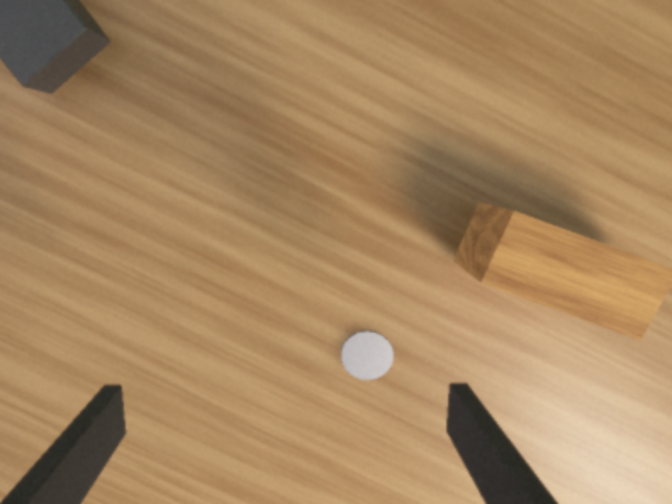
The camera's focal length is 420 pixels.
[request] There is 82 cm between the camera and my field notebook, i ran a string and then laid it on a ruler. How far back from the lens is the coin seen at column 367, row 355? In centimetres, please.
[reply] It's roughly 19.7 centimeters from the lens.
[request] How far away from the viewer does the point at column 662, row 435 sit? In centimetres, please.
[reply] 21.1 centimeters.
